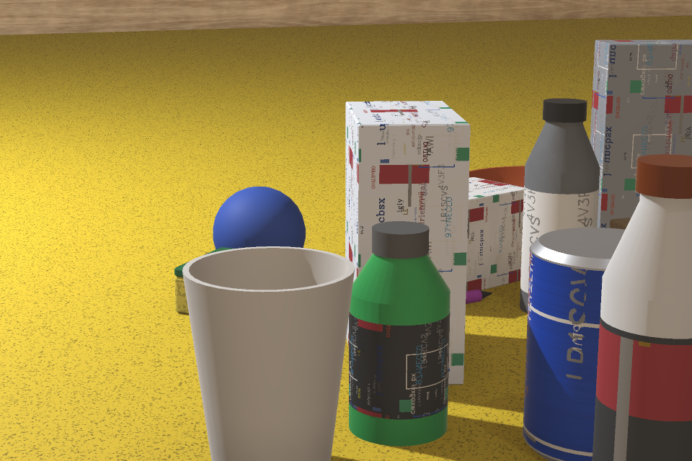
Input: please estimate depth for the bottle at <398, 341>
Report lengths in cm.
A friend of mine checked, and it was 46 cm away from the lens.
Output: 46 cm.
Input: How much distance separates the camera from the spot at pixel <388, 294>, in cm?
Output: 45.9 cm.
